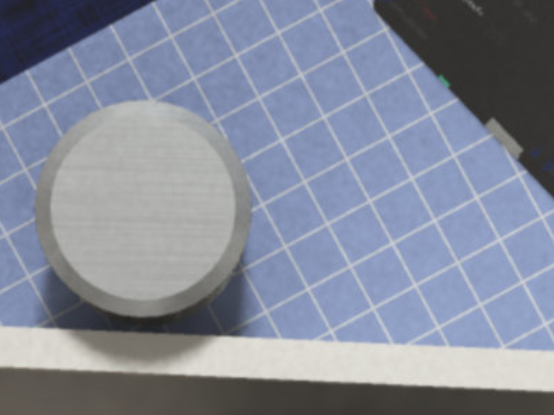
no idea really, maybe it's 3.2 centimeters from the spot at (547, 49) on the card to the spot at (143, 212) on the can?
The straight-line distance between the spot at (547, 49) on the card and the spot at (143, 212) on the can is 17.9 centimeters.
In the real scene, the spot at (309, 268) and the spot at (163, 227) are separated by 14 centimeters, point to point.
